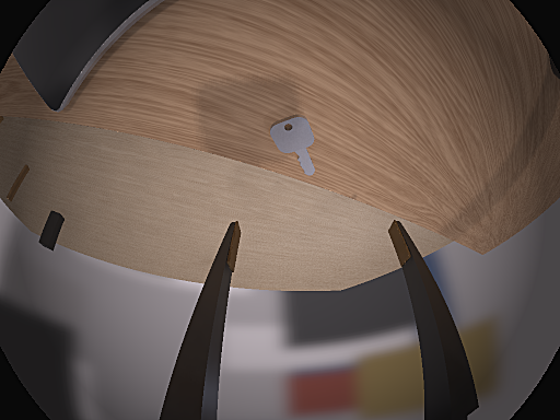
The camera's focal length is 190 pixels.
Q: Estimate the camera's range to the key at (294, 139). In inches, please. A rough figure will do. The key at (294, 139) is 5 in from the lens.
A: 5 in
